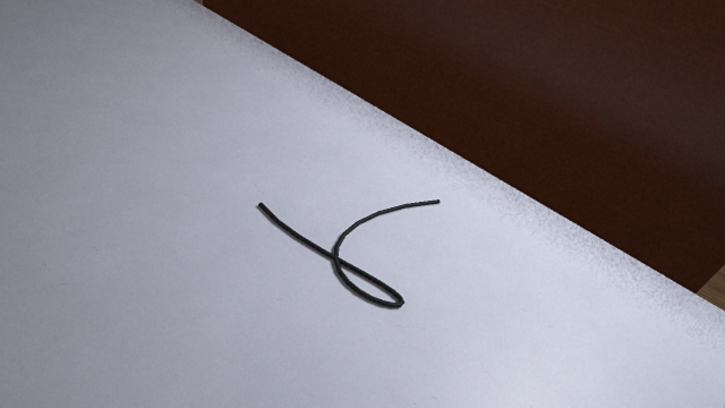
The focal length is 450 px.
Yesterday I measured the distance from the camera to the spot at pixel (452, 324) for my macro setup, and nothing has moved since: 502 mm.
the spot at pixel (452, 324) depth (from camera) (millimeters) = 502
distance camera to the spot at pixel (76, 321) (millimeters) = 408
